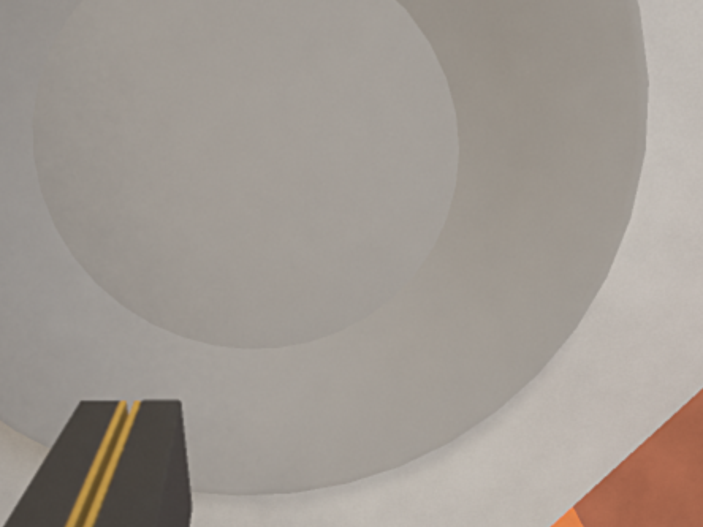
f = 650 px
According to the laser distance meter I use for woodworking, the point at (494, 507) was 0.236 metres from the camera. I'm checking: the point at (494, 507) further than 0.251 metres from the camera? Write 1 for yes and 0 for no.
0
